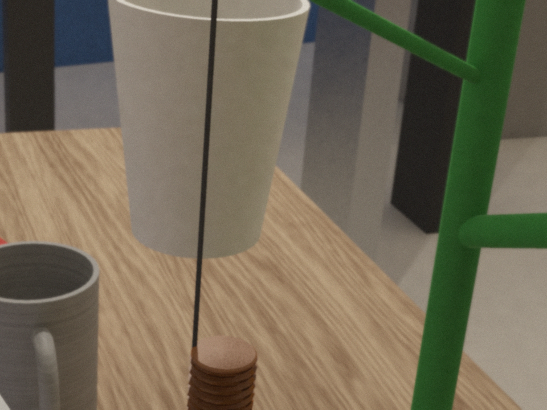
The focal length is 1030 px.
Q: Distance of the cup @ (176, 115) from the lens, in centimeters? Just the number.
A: 42
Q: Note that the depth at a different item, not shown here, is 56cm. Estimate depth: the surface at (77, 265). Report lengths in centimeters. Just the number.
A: 58
